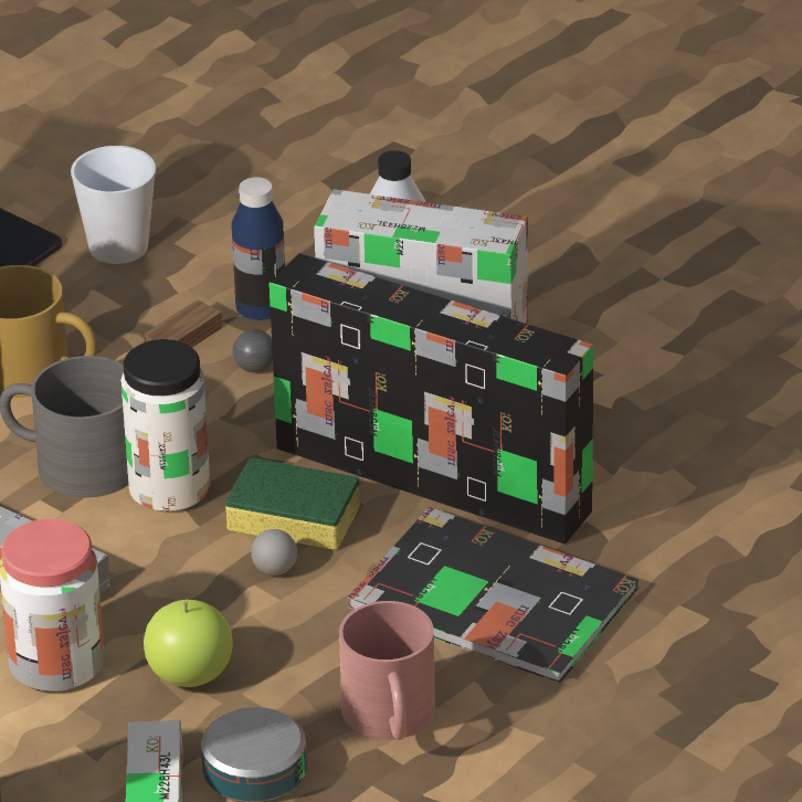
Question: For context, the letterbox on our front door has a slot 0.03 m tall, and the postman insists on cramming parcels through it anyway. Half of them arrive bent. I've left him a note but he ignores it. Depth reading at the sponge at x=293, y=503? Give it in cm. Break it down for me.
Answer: Actual span ≈ 10.9 cm
Edges: (231, 492), (354, 515)
Span in pixels = sqrt((354 - 231)^2 + (515 - 492)^2) = 125 px
Focal length ≈ 4450 px
Distance from the camera = focal length * actual span / span in pixels = 4450 * 10.9 / 125 = 388.0 cm
